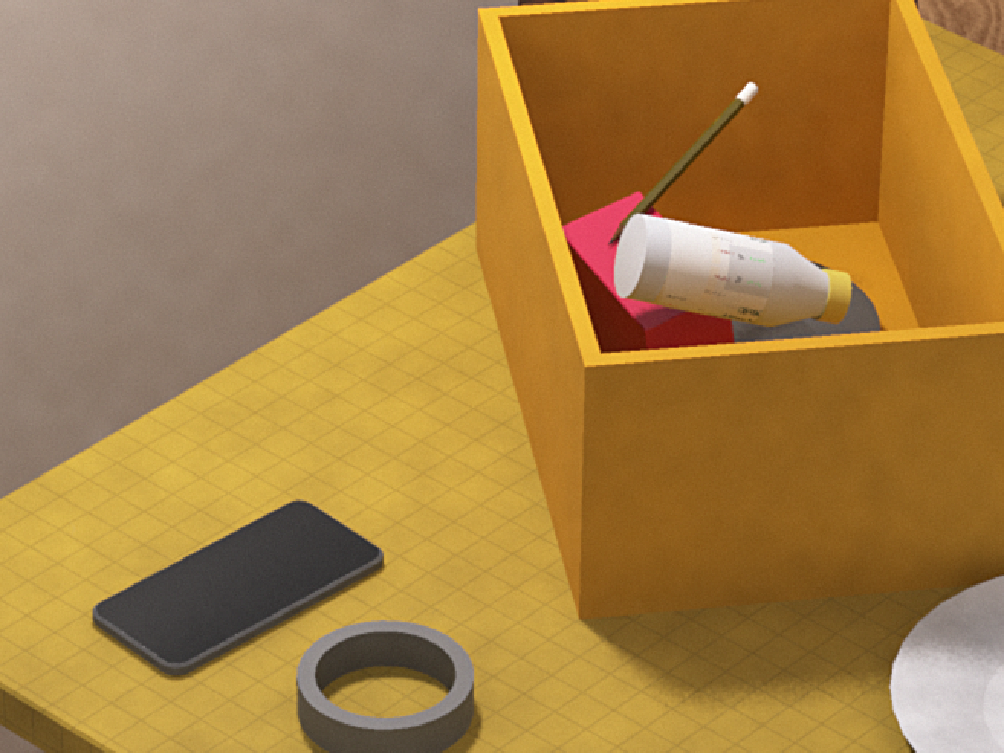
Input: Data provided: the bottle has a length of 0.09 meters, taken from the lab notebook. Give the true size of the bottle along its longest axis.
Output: 0.09 meters.
